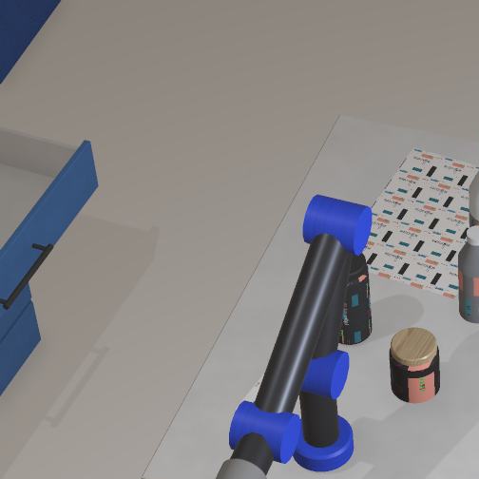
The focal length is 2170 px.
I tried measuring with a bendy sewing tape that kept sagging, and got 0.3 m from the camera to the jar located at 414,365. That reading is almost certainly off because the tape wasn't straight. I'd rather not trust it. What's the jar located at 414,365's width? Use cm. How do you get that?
Distance from the camera ≈ 318.3 cm
Opposite edges: (389, 366), (439, 363)
Apparent span = √((439 - 389)² + (366 - 363)²) = 50 px
Physical span = distance from the camera · apparent span / focal length = 318.3 · 50 / 2170 = 7.3 cm
